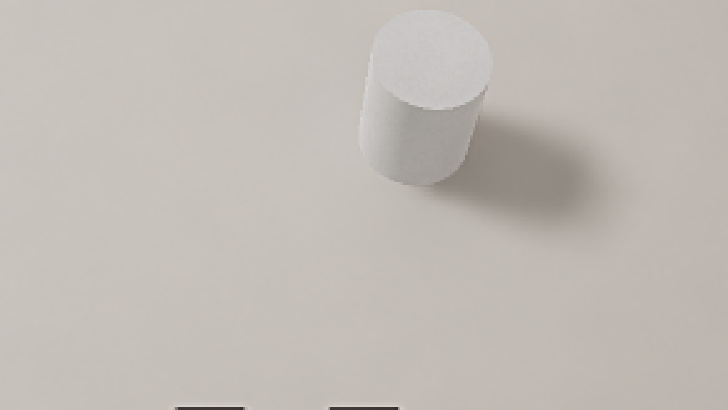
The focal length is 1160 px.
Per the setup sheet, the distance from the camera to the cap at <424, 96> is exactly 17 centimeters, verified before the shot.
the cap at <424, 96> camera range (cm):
17
